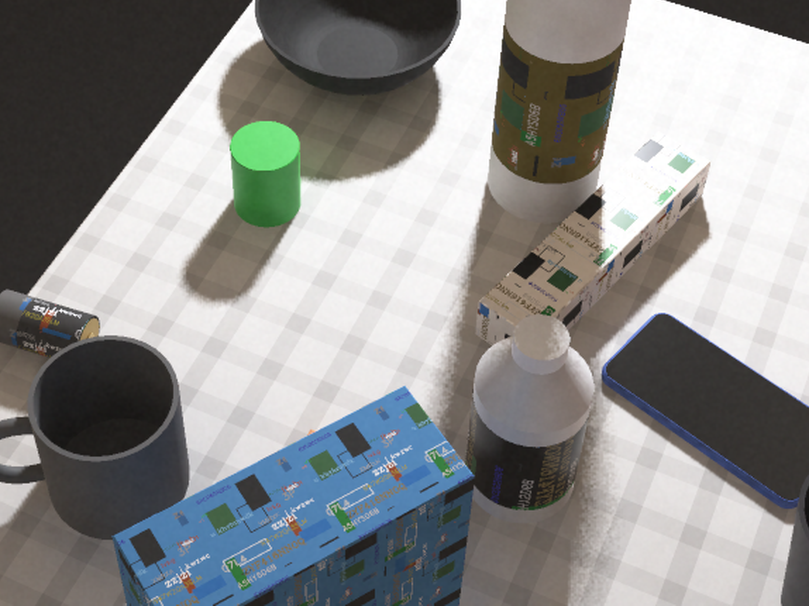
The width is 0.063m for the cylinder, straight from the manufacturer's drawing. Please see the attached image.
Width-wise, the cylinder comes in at 0.063m.
